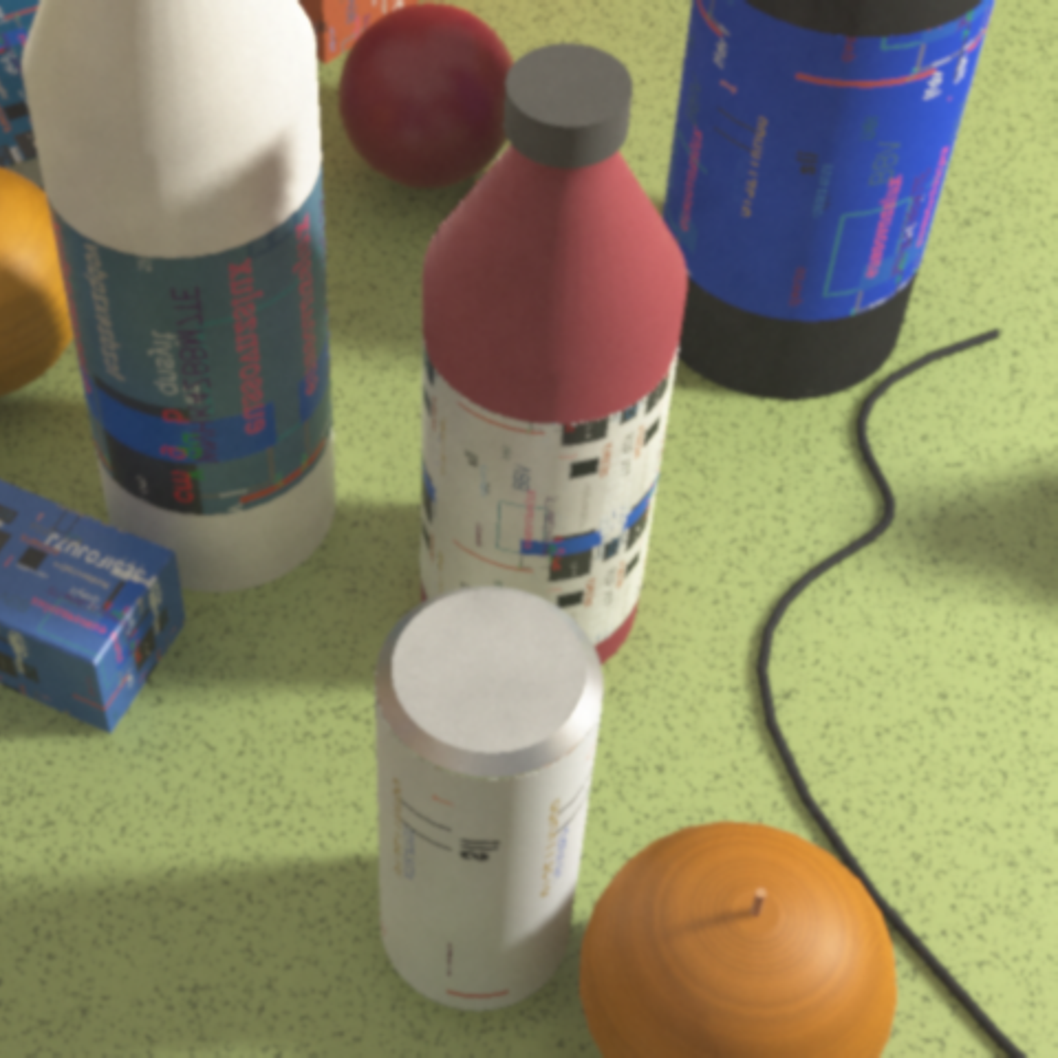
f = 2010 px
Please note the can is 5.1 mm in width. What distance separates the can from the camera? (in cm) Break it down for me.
5.1 mm can't be right, so I'll go by the picture.
True size ≈ 5.1 cm
Opposite edges: (378, 799), (587, 799)
Size in pixels = 587 - 378 = 209 px
Depth = focal length × true size / size in pixels = 2010 × 5.1 / 209 = 49.0 cm
